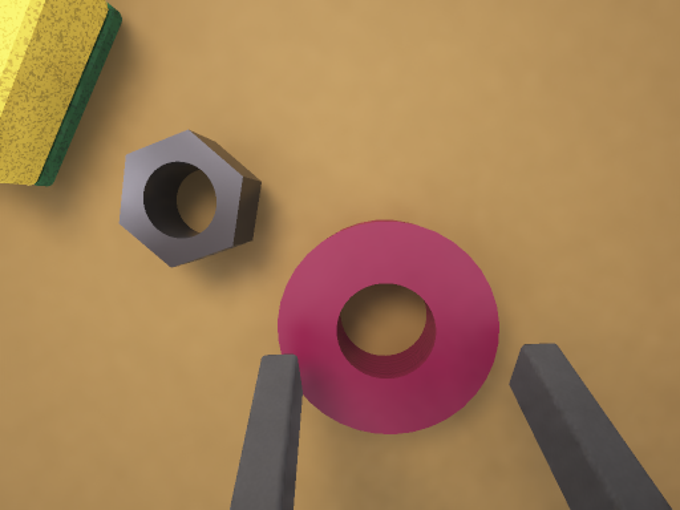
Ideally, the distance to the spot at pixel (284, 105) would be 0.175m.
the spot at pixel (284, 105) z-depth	0.128m
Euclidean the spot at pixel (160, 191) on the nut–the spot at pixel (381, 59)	0.089m
